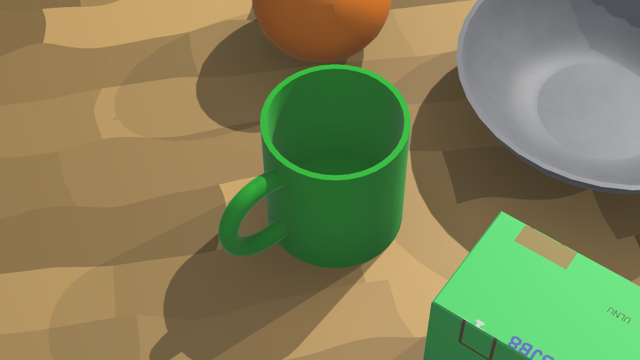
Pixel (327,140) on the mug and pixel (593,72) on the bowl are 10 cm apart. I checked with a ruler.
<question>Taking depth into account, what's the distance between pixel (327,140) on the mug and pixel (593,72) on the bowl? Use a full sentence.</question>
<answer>Measured point to point, pixel (327,140) on the mug and pixel (593,72) on the bowl are 10 cm apart.</answer>
